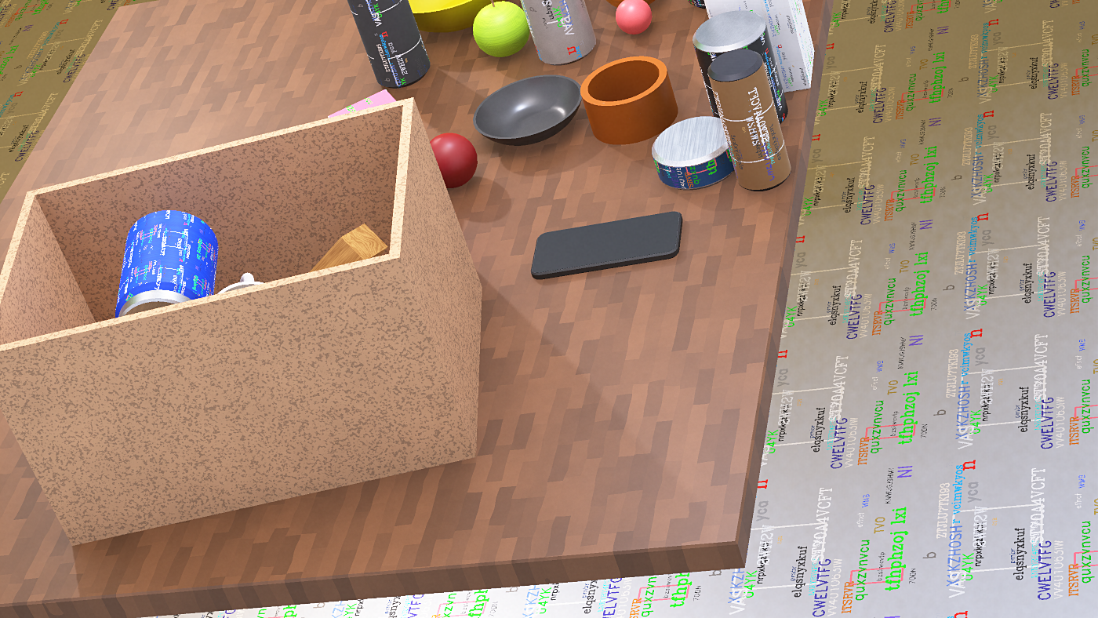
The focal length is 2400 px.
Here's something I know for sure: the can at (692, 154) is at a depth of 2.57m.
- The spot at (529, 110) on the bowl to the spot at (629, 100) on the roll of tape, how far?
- 0.18m.
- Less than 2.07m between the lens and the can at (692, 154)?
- No.
